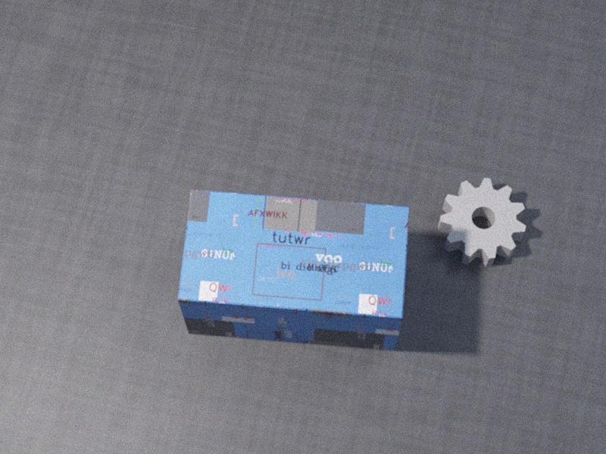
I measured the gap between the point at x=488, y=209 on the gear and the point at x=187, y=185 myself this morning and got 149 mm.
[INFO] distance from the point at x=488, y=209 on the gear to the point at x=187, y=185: 149 mm.
